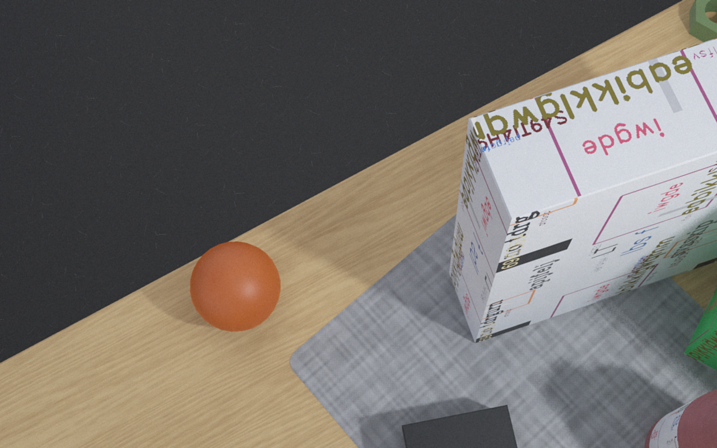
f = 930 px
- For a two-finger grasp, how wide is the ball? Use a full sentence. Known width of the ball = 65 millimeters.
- The ball measures 65 millimeters across.
